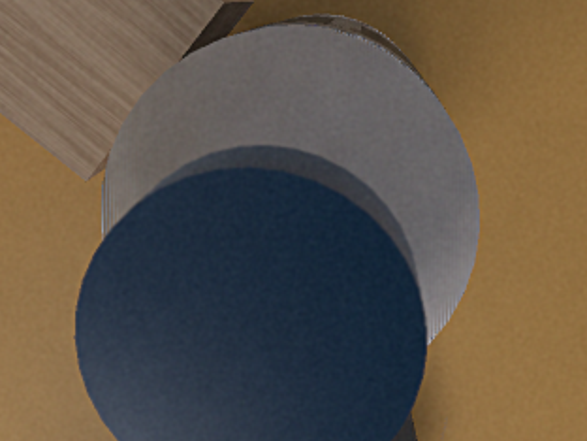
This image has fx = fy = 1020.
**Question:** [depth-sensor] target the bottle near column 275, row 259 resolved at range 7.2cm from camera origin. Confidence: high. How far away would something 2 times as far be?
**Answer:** 14.4cm.

